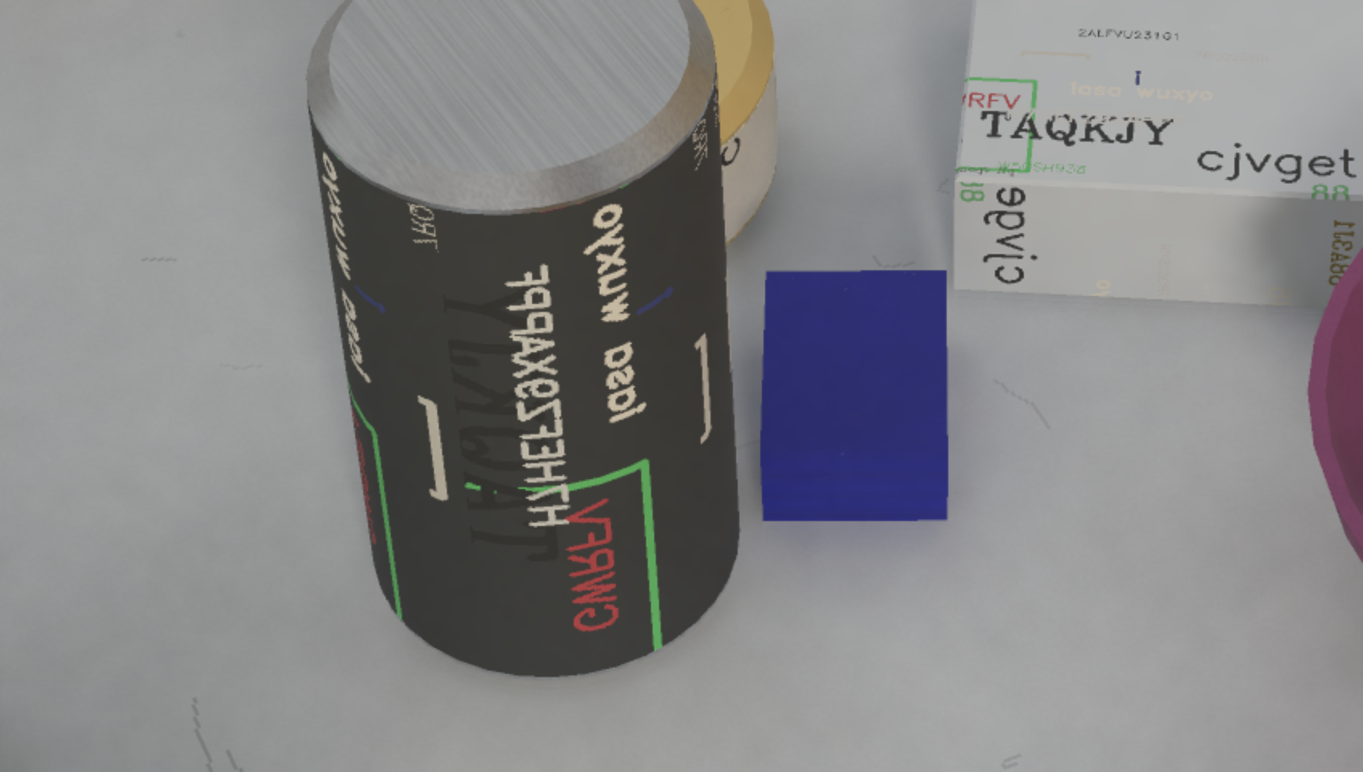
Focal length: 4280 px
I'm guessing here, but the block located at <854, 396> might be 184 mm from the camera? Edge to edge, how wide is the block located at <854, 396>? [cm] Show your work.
Distance ≈ 77.1 cm
Edge pixels: (762, 395), (947, 395)
Size in pixels = 947 - 762 = 185 px
Real size = distance · size in pixels / focal length = 77.1 · 185 / 4280 = 3.3 cm
